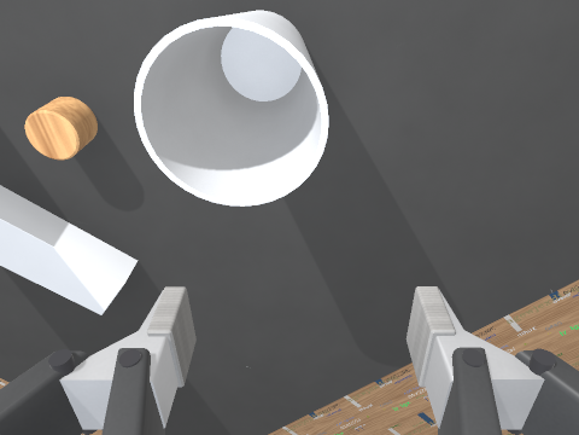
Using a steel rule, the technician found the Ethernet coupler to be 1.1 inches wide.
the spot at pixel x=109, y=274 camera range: 13.2 inches
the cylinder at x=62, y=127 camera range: 10.6 inches
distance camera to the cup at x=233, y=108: 10.2 inches
